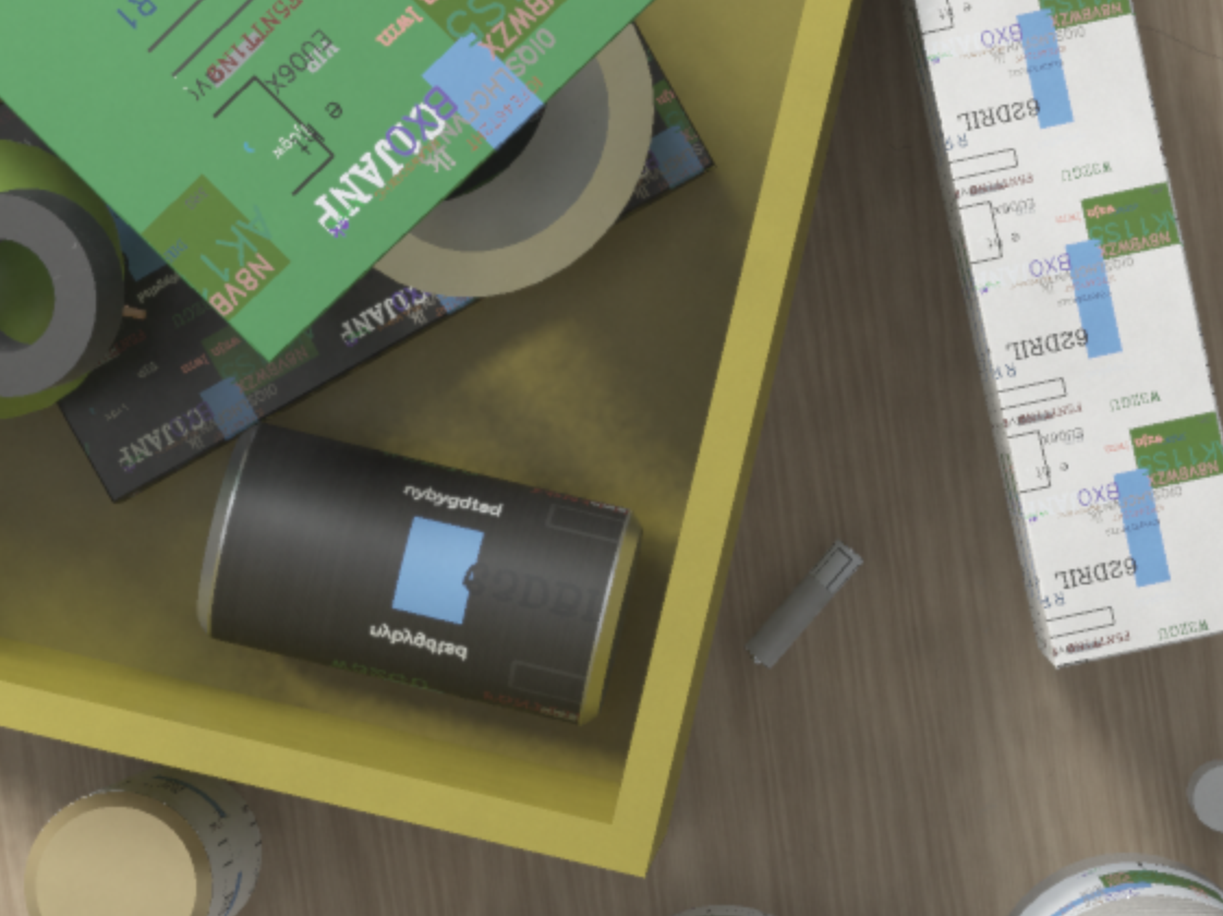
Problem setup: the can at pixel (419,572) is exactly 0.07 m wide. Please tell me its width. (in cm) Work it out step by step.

Actual span = 7.0 cm (your figure)
Answer: 7.0 cm
